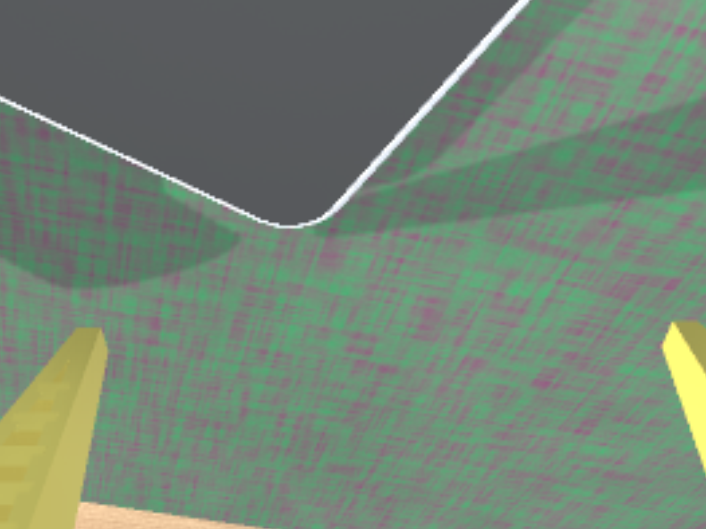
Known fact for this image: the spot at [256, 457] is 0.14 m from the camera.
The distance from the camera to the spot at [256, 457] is 0.14 m.
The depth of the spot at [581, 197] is 0.095 m.
